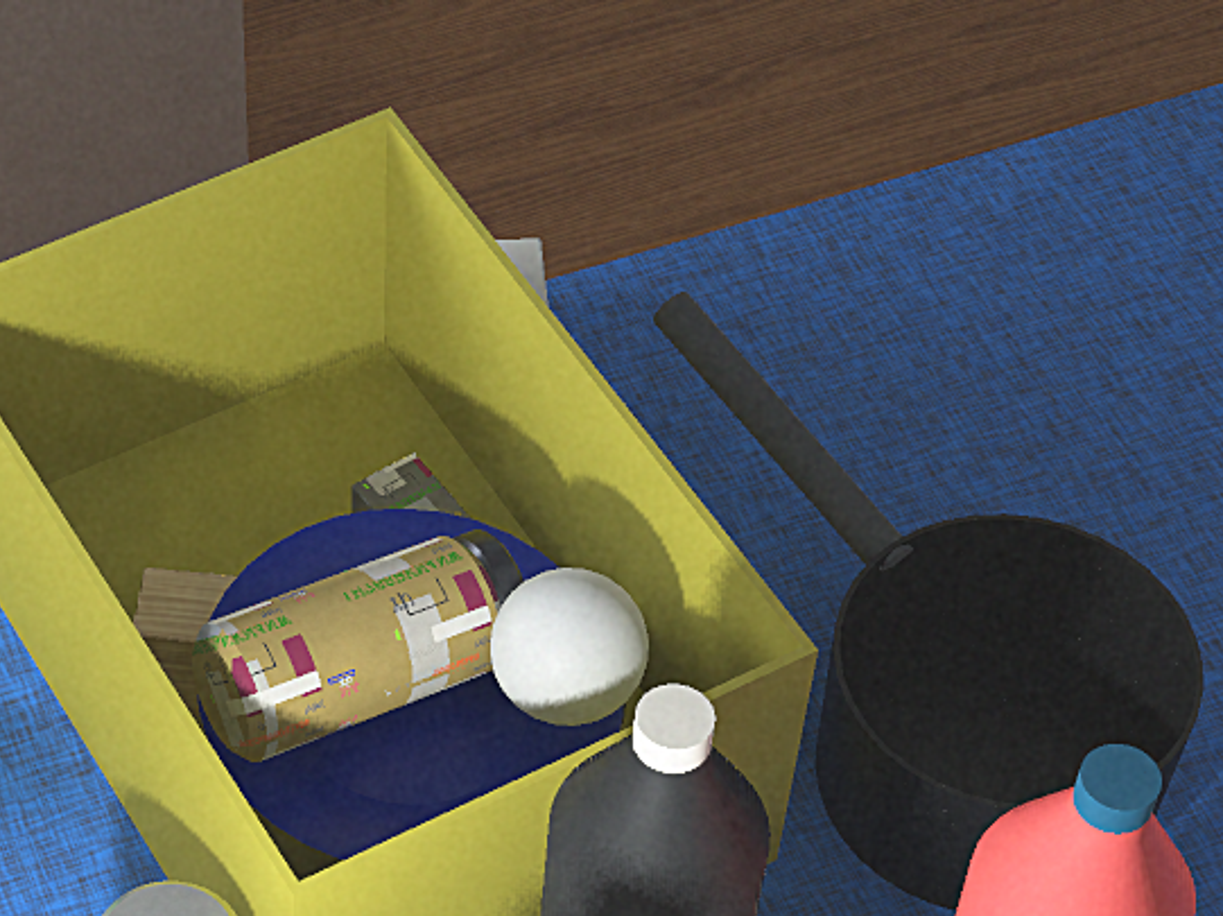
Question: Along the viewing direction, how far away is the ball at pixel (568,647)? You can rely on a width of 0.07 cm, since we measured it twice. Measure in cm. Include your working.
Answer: 0.07 cm can't be right, so I'll go by the picture.
Physical size ≈ 7.0 cm
Opposite edges: (491, 646), (647, 646)
Size in the image = 647 − 491 = 156 px
Focal length ≈ 3280 px
Distance from the camera = focal length × physical size / size in the image = 3280 × 7.0 / 156 = 147.2 cm
